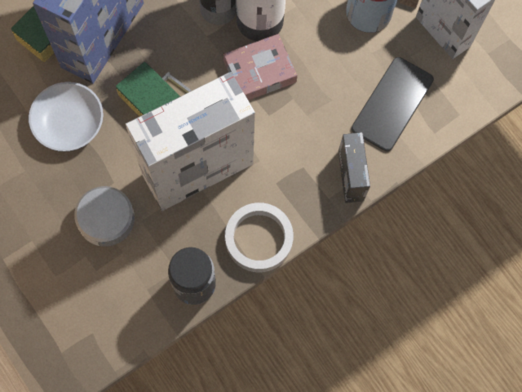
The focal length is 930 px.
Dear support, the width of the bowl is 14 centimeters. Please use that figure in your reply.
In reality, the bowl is 14 centimeters wide.
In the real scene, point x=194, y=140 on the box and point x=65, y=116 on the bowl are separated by 40 centimeters, point to point.
